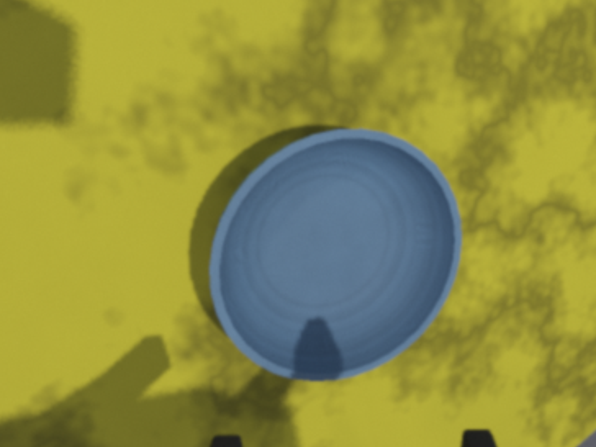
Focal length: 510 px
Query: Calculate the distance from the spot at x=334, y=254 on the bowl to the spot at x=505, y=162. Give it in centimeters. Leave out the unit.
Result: 8.7
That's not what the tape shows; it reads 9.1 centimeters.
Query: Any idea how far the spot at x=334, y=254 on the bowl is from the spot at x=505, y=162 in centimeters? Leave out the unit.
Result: 9.1
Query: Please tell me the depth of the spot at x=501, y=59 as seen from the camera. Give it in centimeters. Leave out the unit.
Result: 21.2
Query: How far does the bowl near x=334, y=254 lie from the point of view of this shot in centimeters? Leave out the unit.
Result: 21.3
